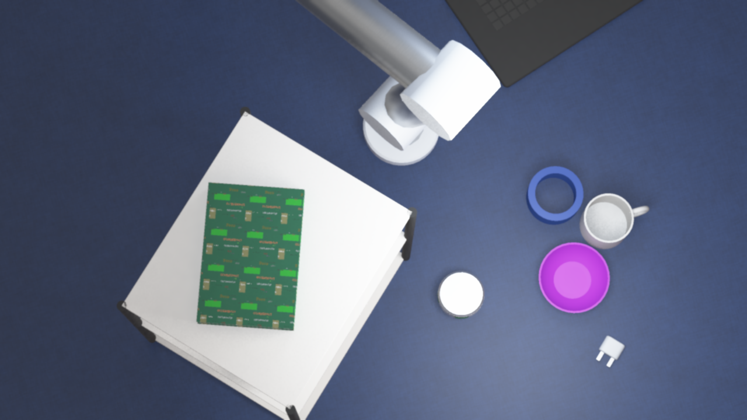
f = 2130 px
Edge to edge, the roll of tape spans 0.3 ft.
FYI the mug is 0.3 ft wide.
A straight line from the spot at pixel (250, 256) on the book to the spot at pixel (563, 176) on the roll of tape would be 2.5 ft long.
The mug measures 0.3 ft across.
